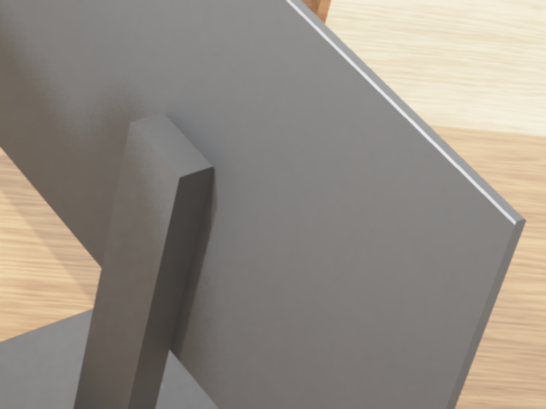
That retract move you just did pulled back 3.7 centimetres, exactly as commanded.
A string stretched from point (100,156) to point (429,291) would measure 33 centimetres.
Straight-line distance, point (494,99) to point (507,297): 164.8 centimetres.
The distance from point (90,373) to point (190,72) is 26.4 centimetres.
